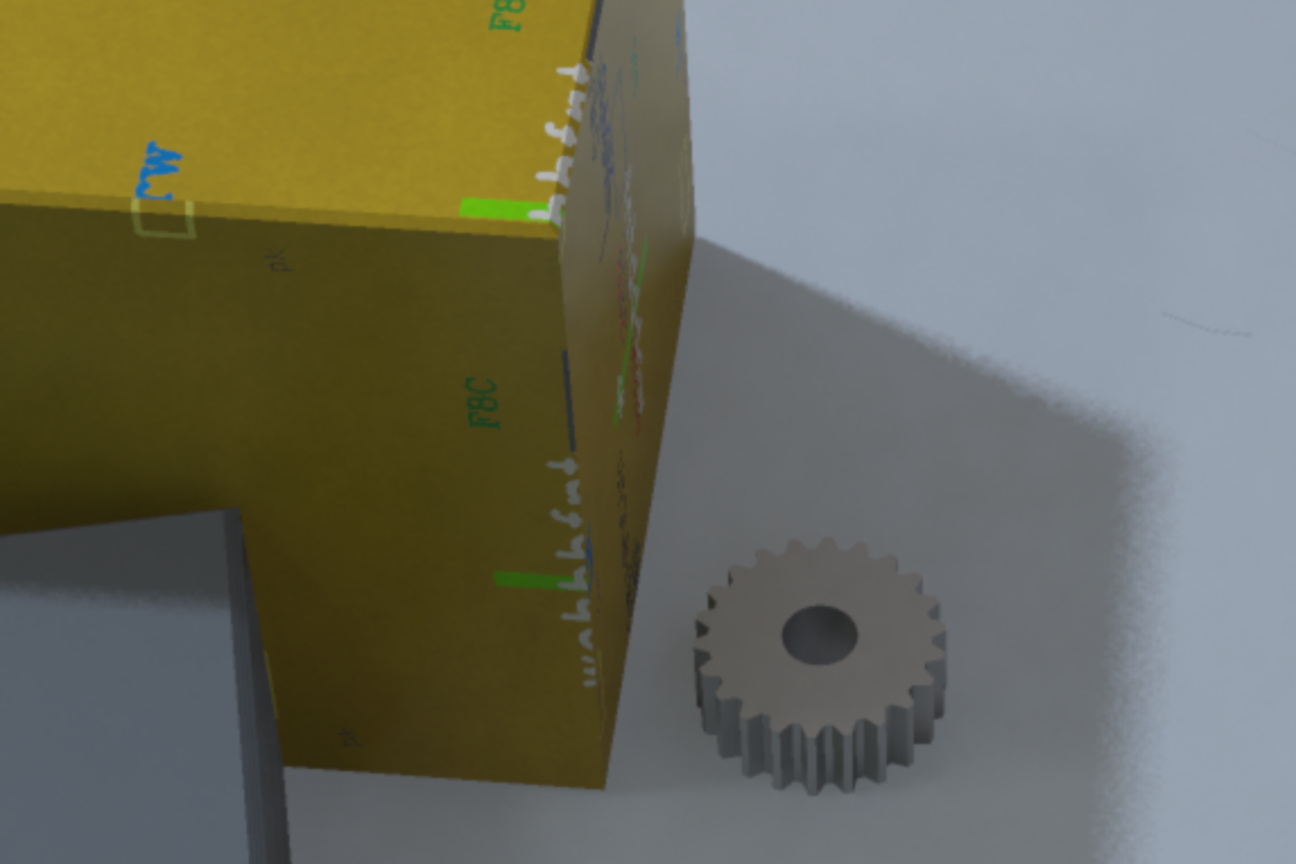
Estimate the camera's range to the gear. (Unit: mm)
412mm
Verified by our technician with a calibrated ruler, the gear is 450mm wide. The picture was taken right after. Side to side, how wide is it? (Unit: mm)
That 450mm doesn't fit this picture. I'd estimate 22mm.
